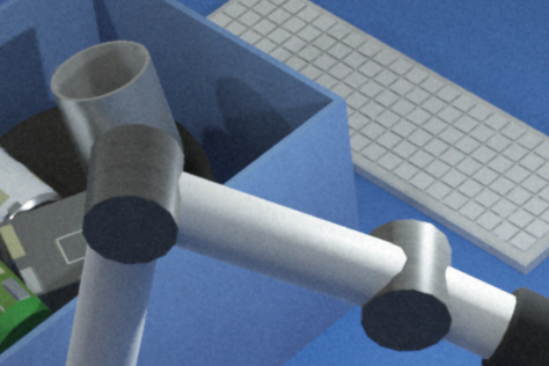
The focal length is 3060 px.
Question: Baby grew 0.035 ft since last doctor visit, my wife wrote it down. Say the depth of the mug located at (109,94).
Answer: about 7.8 ft

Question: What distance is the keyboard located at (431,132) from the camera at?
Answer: about 8.6 ft

